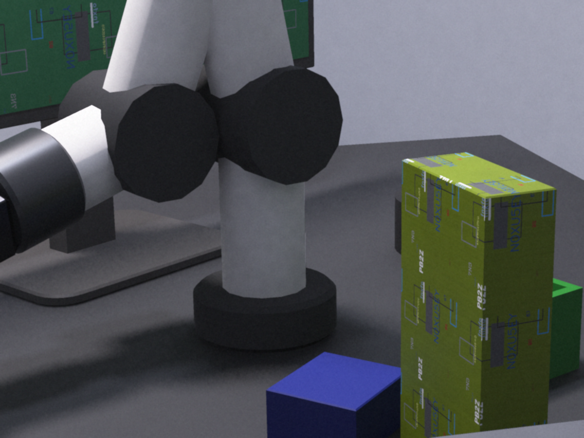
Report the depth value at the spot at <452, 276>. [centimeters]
66.9 cm
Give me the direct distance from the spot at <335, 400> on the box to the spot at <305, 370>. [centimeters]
4.9 cm
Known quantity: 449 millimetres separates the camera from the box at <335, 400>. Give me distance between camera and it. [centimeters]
44.9 cm
